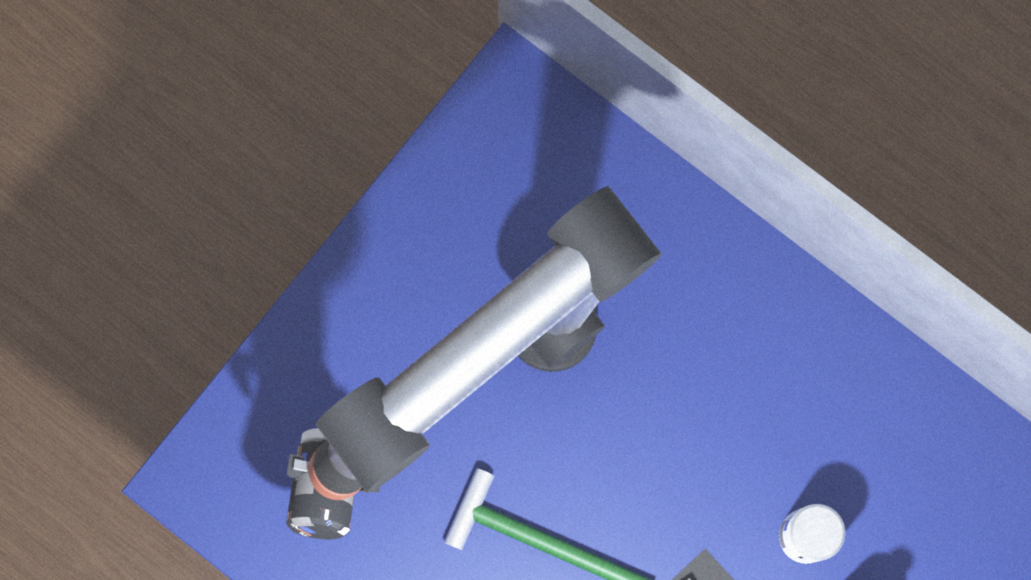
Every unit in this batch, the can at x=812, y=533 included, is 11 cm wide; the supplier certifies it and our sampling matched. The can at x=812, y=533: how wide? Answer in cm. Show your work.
Physical size = 11.0 cm (given)
Answer: 11.0 cm
